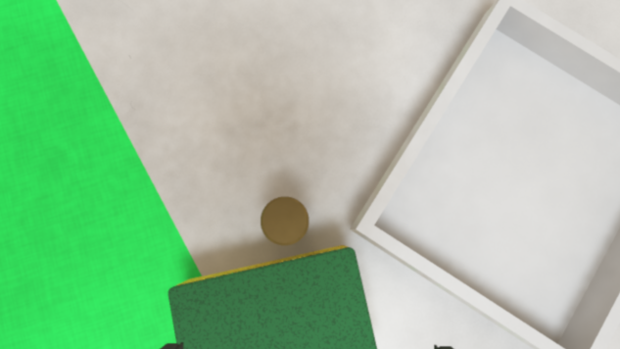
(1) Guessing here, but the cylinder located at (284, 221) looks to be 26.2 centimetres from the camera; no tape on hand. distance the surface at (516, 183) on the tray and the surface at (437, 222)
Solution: 5.7 centimetres.
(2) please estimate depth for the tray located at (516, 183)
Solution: 26.8 centimetres.
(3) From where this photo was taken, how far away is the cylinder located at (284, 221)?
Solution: 22.8 centimetres.
